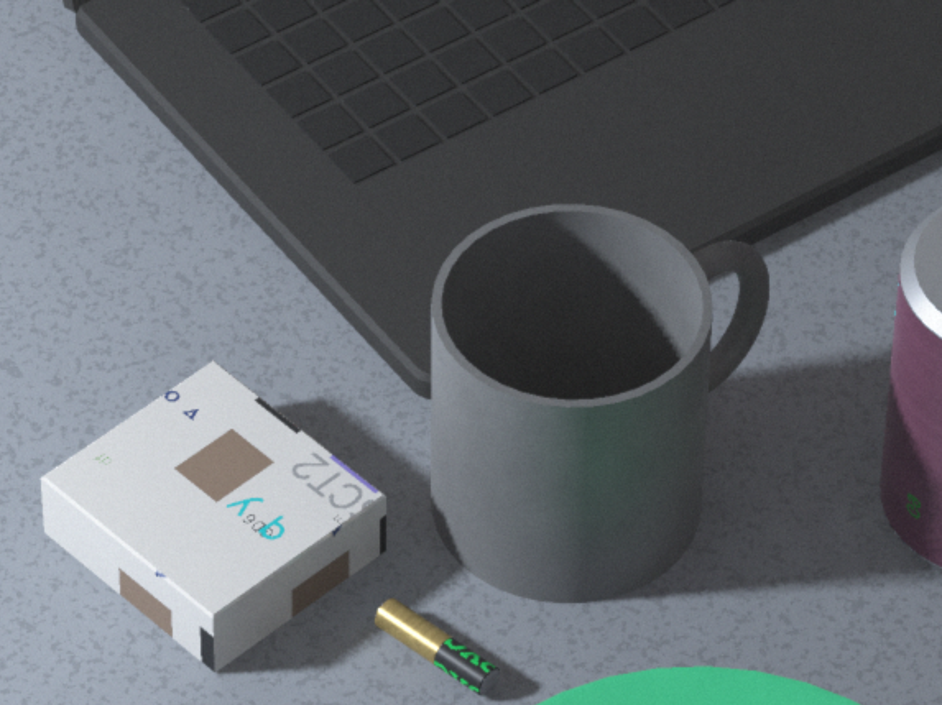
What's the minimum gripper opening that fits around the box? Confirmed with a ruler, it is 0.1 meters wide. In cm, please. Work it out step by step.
Actual size = 10.0 cm (as stated)
No estimate is needed, so the answer is 10.0 cm.
